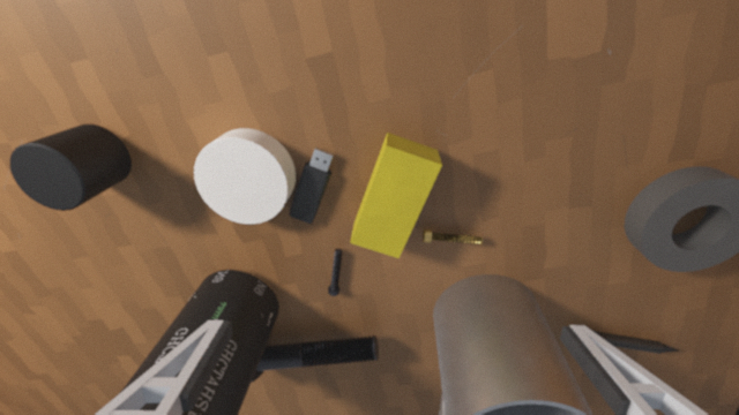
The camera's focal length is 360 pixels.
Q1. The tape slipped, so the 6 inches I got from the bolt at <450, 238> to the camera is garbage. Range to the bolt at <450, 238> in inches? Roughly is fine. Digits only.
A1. 10

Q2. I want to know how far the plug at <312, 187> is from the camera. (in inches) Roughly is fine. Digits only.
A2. 9

